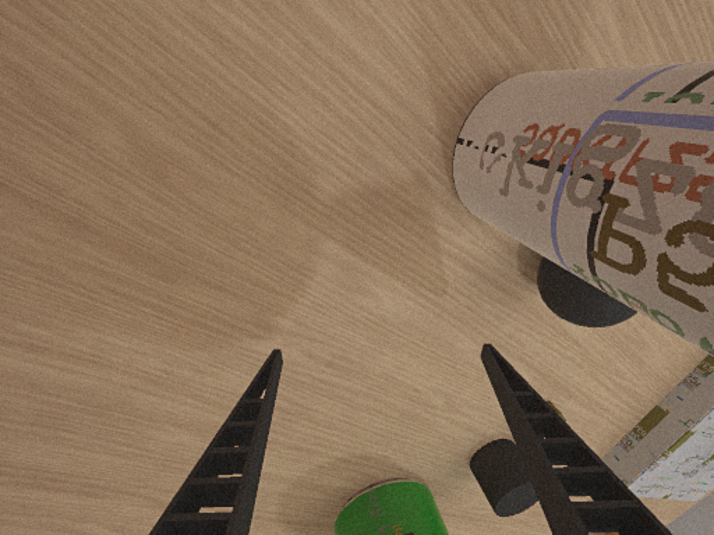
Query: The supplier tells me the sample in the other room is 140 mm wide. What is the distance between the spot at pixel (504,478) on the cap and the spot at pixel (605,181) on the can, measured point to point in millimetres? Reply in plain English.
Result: Straight-line distance, the spot at pixel (504,478) on the cap to the spot at pixel (605,181) on the can: 199 mm.
